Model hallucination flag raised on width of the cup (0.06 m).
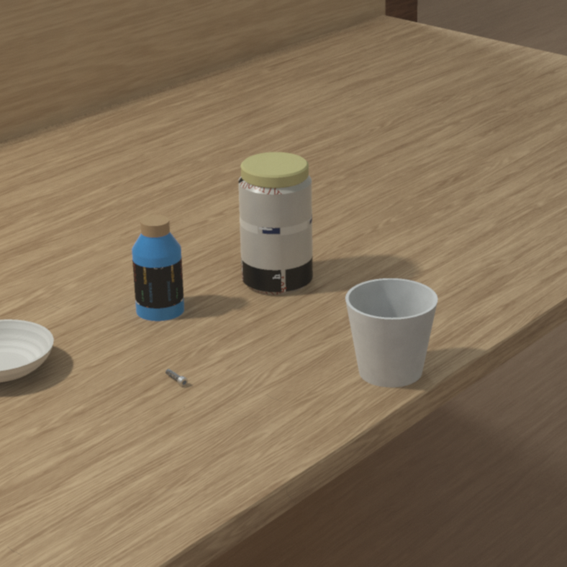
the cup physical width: 0.08 m
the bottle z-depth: 1.55 m
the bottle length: 0.11 m
